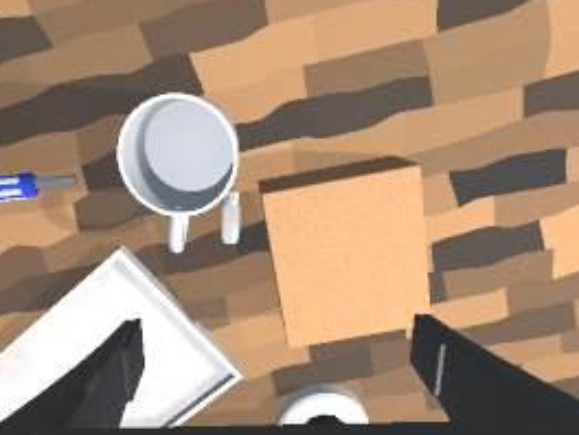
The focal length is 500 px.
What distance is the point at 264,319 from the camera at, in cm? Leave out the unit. 45.6
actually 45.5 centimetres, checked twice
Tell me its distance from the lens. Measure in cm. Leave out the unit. 45.5
